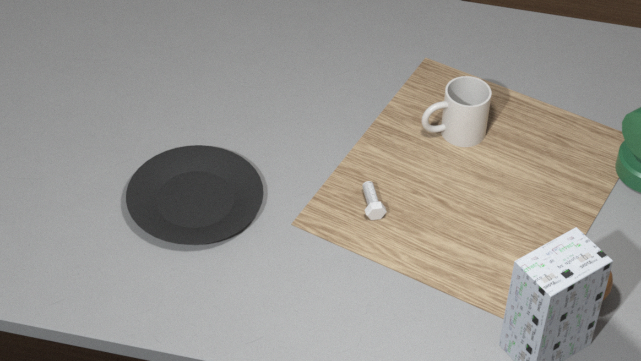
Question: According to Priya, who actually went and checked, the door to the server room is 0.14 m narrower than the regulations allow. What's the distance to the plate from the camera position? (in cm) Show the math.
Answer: Actual size ~ 18.8 cm
Endpoints: (126, 195), (263, 195)
Size in the image = 263 - 126 = 137 px
Focal length ~ 1300 px
Distance = focal length * actual size / size in the image = 1300 * 18.8 / 137 = 178.4 cm
